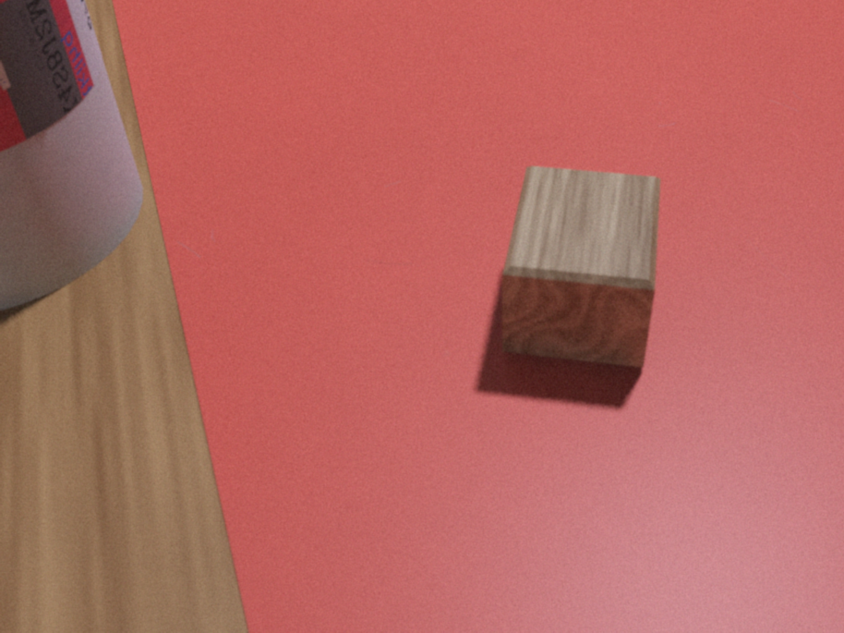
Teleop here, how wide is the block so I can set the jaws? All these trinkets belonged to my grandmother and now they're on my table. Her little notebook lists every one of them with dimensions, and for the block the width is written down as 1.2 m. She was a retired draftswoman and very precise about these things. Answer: Roughly 1.2 inches. The 1.2 m figure must have the wrong number or unit.
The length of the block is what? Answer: 1.7 inches.
